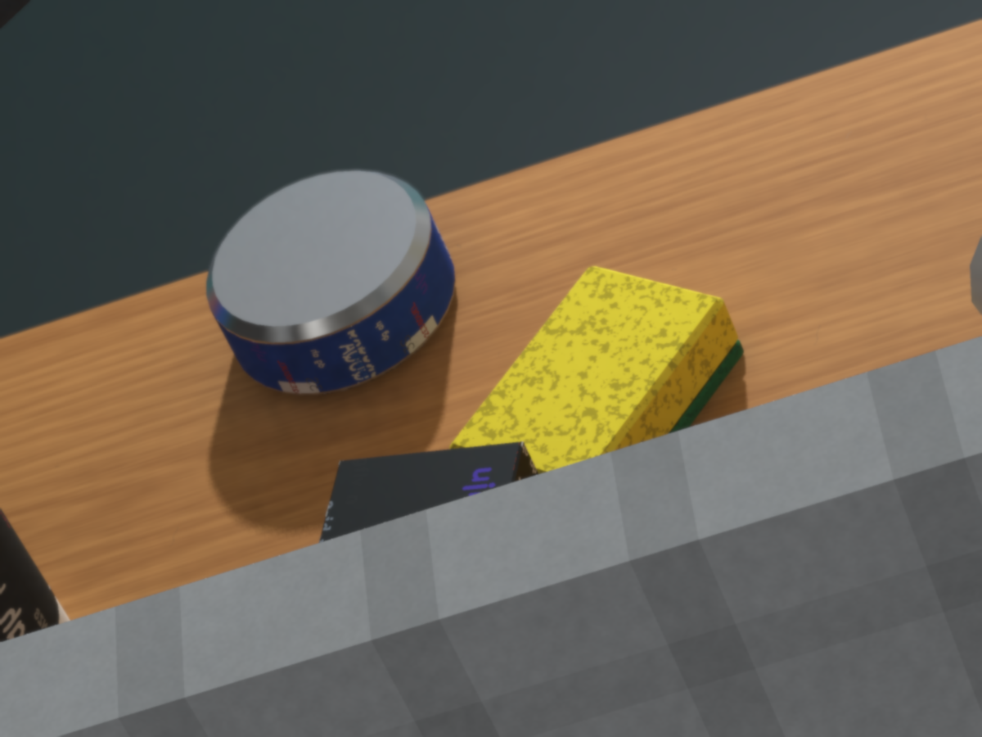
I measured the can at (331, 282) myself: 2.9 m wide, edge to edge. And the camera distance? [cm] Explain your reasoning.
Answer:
2.9 m can't be right, so I'll go by the picture.
Actual size ≈ 8.4 cm
Edge pixels: (224, 336), (438, 229)
Size in the image = sqrt((438 - 224)^2 + (336 - 229)^2) = 239 px
Focal length ≈ 3740 px
Distance = focal length * actual size / size in the image = 3740 * 8.4 / 239 = 131.4 cm
